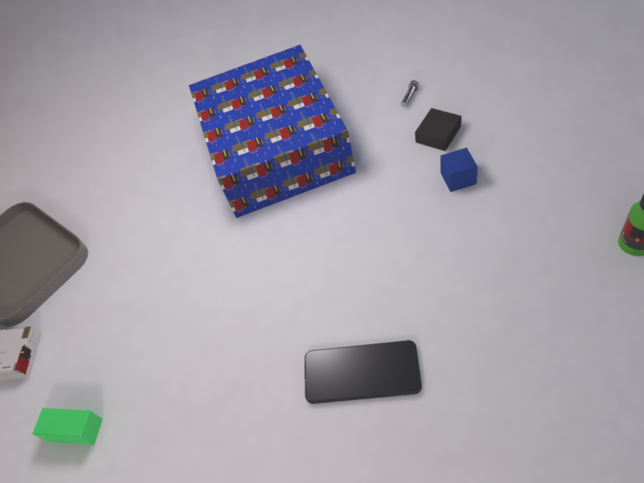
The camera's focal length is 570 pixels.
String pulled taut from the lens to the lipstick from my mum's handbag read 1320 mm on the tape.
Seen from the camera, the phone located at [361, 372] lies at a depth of 741 mm.
